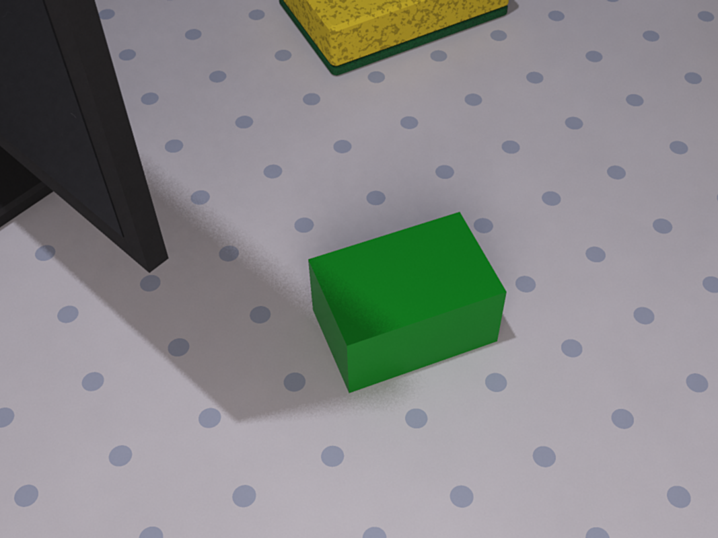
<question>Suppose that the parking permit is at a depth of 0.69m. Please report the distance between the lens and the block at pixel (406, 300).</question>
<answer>0.39m</answer>
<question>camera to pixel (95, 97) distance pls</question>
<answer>0.25m</answer>
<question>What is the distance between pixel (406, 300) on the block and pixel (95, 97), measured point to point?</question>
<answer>0.17m</answer>
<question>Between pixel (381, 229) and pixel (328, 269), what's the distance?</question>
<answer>0.07m</answer>
